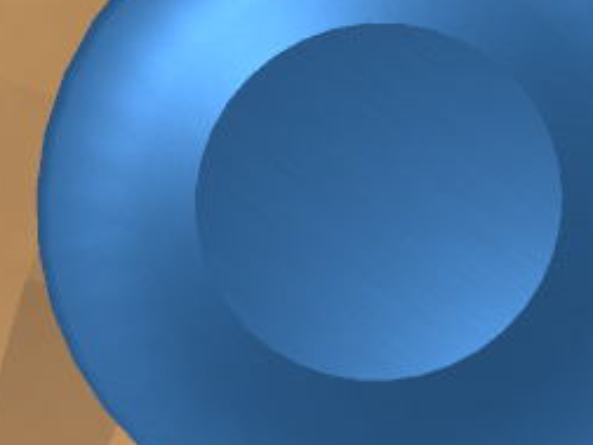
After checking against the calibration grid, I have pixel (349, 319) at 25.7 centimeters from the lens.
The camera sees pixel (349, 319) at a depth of 25.7 centimeters.
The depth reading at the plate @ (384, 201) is 24.9 centimeters.
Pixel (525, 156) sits 24.7 centimeters from the camera.
